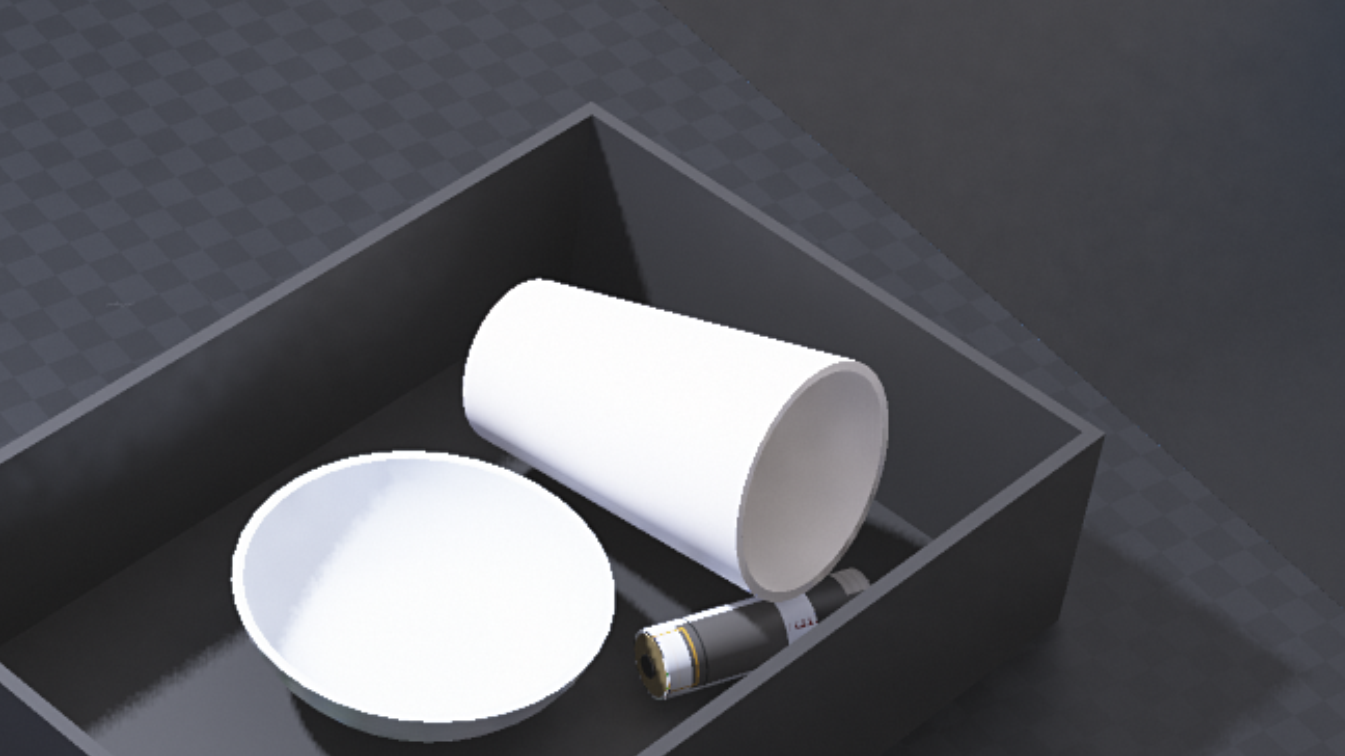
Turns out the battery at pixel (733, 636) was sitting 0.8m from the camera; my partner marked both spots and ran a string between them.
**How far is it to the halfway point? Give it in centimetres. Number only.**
40

